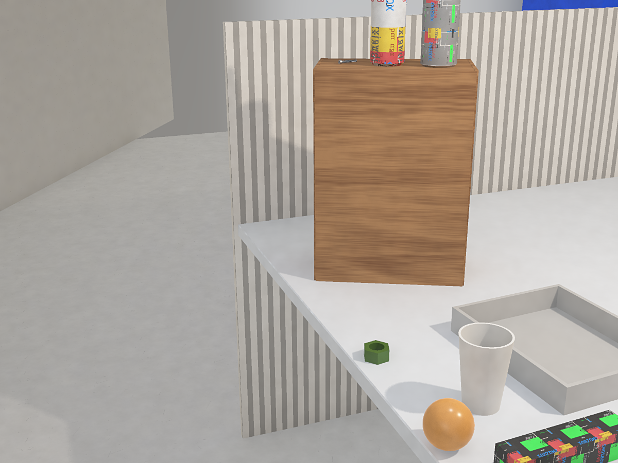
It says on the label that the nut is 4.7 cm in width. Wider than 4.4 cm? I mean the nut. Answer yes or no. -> Yes.
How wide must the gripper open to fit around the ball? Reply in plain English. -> 7.9 cm
